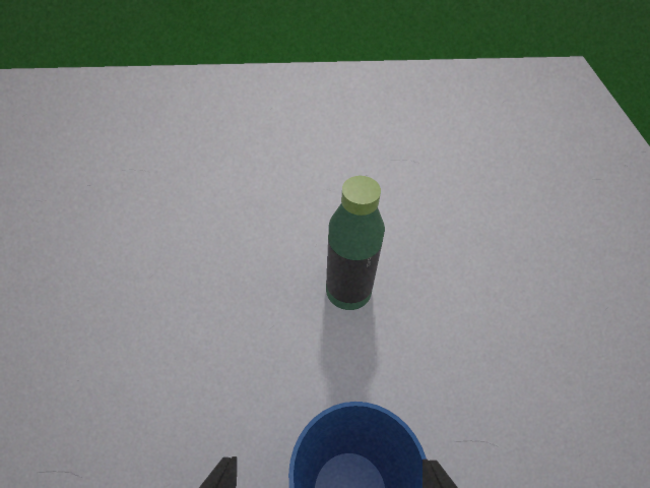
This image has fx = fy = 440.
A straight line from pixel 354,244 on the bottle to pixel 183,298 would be 20.2 cm long.
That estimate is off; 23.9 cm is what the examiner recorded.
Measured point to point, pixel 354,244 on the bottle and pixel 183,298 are 23.9 cm apart.
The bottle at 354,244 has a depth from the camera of 42.5 cm.
